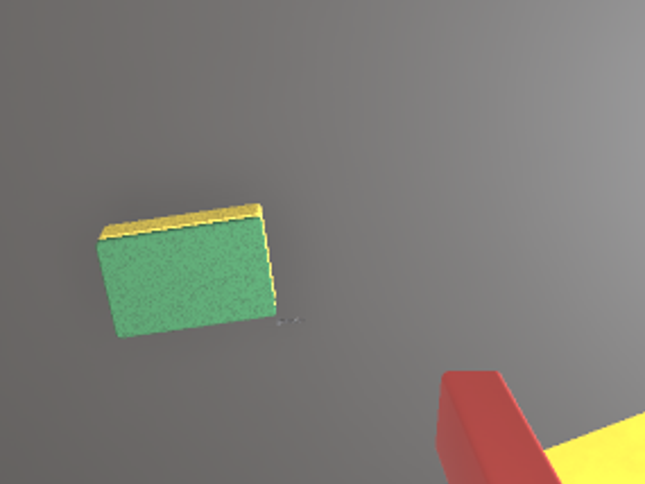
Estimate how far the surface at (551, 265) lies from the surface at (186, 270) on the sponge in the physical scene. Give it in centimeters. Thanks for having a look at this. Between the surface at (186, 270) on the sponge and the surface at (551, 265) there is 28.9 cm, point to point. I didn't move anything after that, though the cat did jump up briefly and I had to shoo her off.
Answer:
The vector from the surface at (186, 270) on the sponge to the surface at (551, 265) has a length of 28.9 centimetres.
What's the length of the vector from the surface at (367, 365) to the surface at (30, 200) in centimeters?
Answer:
As the crow flies, the surface at (367, 365) to the surface at (30, 200) is 30.1 centimetres.
